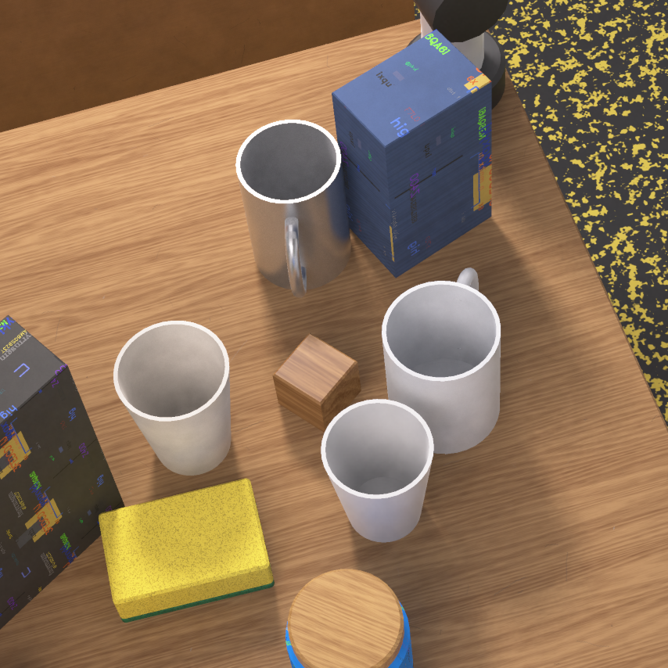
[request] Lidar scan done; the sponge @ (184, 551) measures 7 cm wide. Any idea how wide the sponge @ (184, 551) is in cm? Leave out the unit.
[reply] 7
